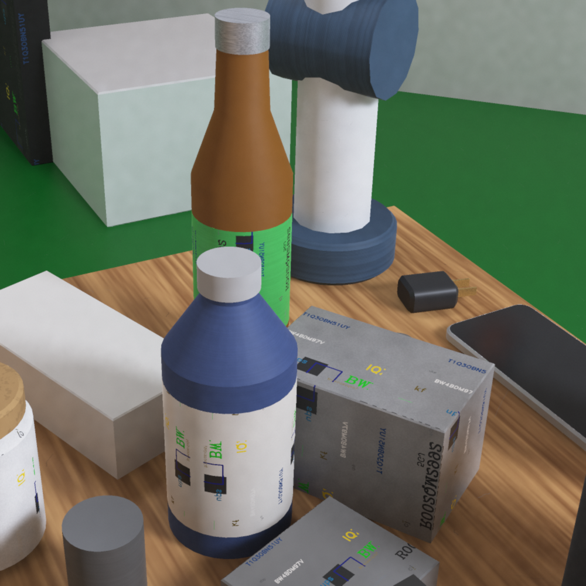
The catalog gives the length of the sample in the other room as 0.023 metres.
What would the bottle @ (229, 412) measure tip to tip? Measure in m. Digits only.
0.162
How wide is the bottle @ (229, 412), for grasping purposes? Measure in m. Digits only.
0.064
